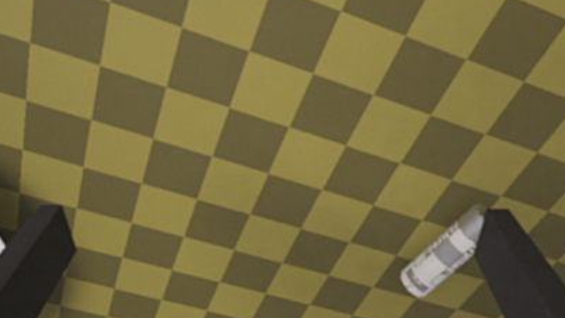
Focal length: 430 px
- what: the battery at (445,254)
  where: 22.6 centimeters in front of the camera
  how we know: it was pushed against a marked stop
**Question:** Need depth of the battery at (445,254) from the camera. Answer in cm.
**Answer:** The camera is 22.6 cm from the battery at (445,254).

